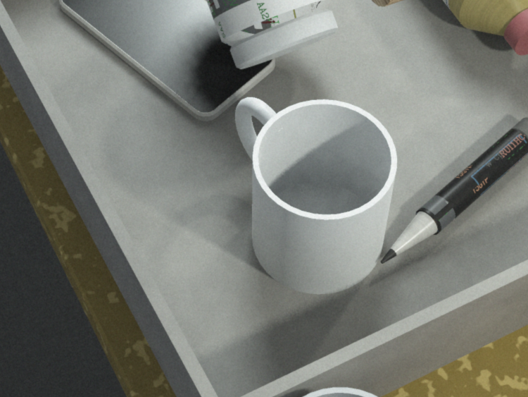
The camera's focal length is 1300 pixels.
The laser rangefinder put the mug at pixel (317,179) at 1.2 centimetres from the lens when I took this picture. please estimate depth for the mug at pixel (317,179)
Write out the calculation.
1.2 centimetres can't be right, so I'll go by the picture.
True span ≈ 11.3 cm
Edges: (316, 100), (316, 293)
Apparent span = 293 - 100 = 193 px
Depth = focal length × true span / apparent span = 1300 × 11.3 / 193 = 76.1 cm
